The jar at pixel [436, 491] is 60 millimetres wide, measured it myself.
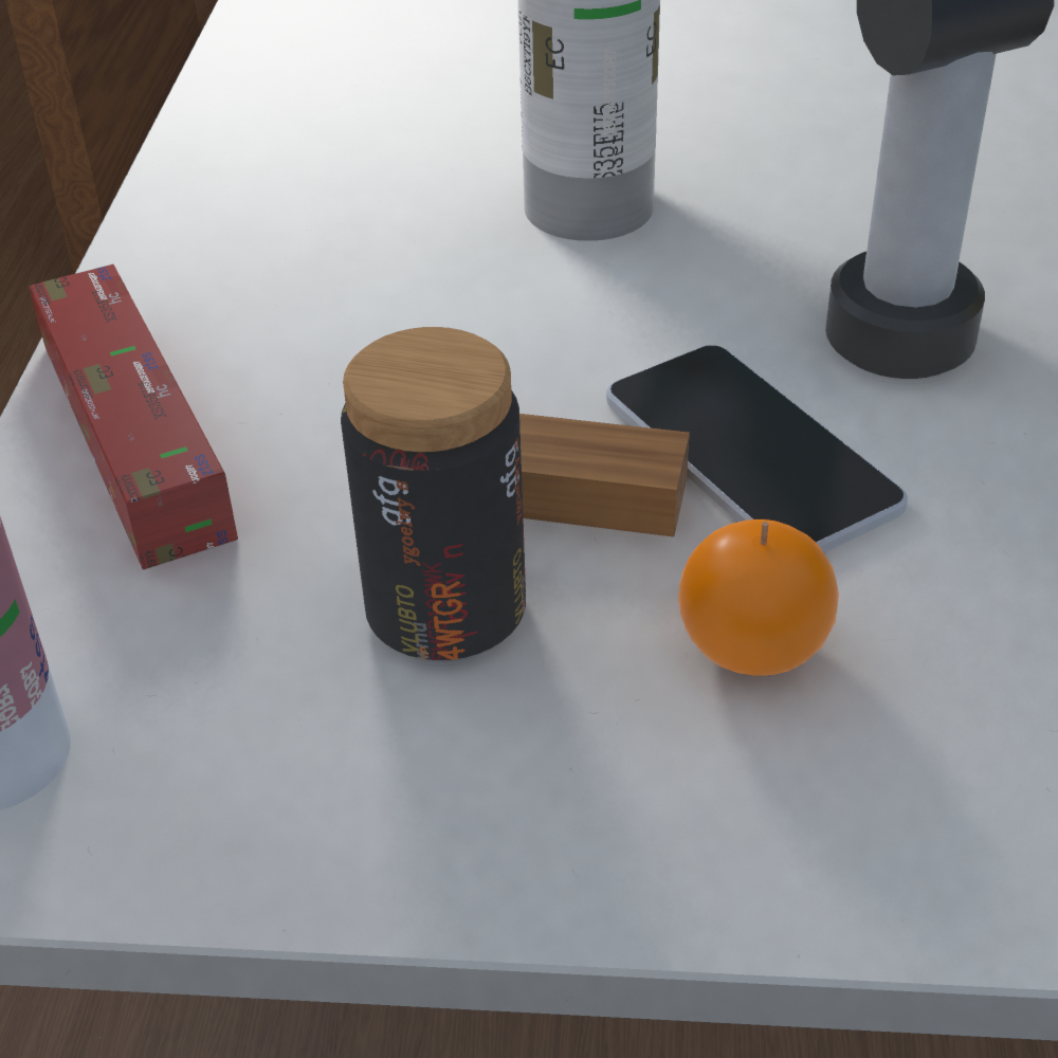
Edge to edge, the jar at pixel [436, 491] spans 60 millimetres.
